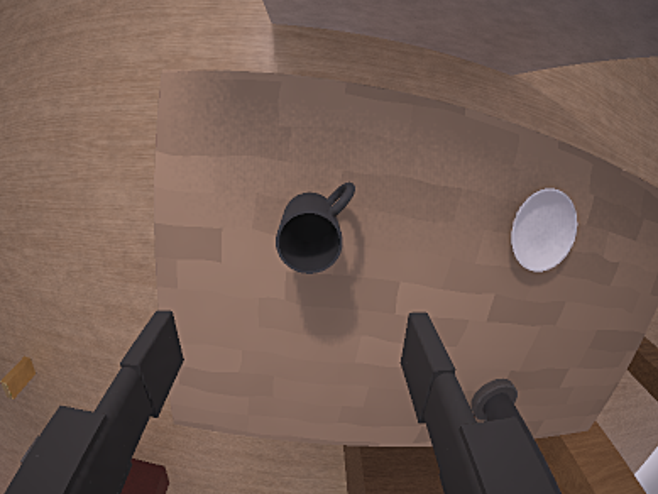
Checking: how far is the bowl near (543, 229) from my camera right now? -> approx. 0.448 metres
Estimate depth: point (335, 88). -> approx. 0.385 metres
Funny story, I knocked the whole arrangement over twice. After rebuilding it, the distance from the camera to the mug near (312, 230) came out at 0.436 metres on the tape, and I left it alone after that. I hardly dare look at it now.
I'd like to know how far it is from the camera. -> 0.436 metres
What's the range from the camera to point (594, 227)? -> approx. 0.455 metres
